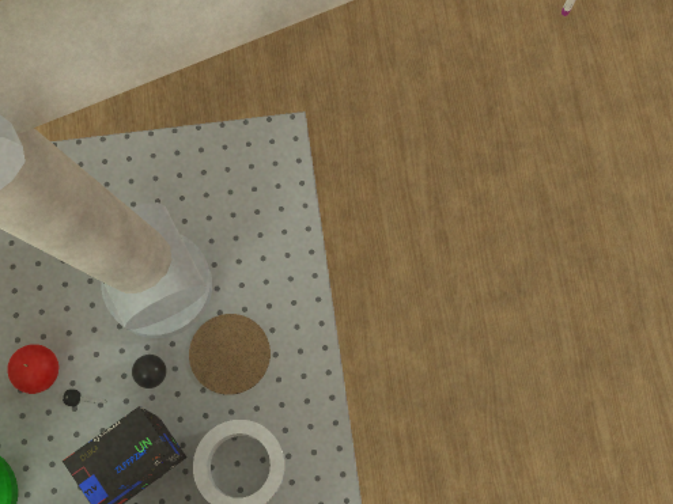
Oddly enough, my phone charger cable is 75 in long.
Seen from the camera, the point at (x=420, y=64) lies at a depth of 87 in.
